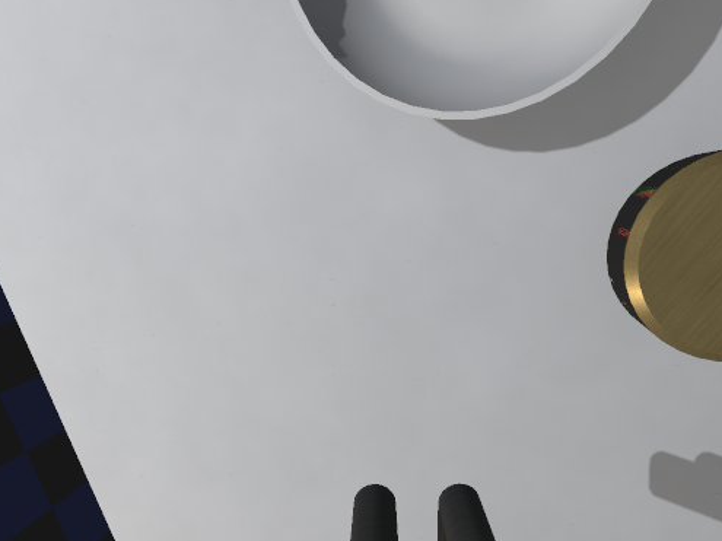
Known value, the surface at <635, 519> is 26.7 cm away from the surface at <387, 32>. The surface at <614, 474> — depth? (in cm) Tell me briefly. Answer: 22.9 cm.
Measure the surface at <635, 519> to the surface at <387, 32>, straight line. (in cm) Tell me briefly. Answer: It comes to 26.7 cm.
